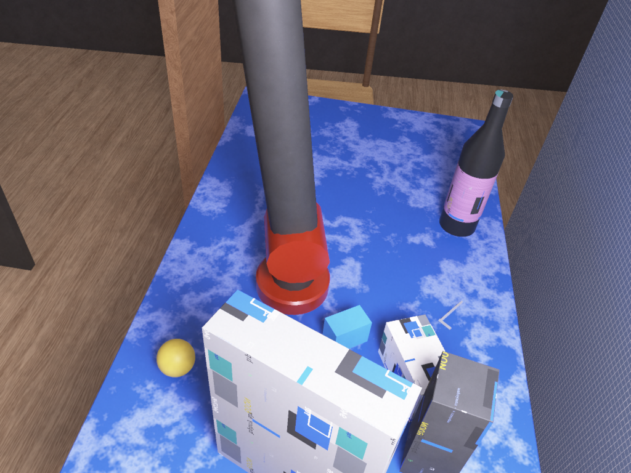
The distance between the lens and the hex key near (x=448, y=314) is 936 millimeters.
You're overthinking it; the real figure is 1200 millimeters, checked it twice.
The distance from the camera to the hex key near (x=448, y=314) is 1200 millimeters.
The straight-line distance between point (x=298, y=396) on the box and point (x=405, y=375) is 394 millimeters.
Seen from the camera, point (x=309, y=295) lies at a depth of 1158 millimeters.
